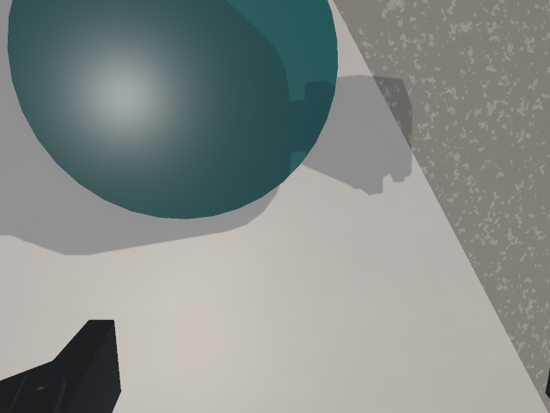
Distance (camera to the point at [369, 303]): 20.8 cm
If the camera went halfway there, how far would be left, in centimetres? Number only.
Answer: 10.4
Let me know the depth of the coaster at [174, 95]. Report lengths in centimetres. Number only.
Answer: 17.1
